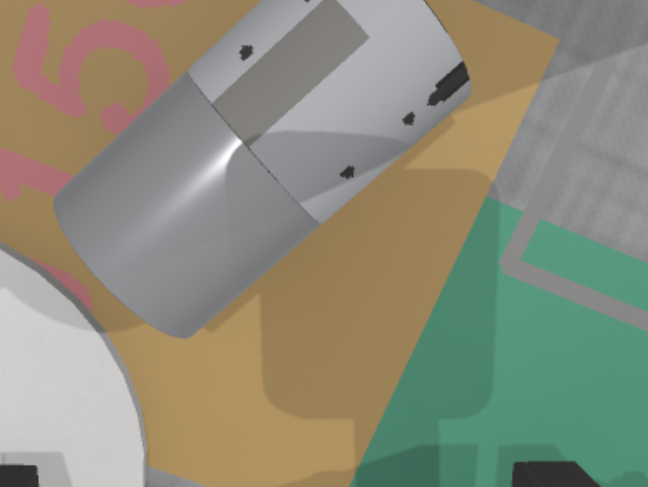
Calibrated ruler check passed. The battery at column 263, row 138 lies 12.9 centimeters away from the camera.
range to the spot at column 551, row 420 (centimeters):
19.2
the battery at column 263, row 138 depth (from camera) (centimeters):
12.9
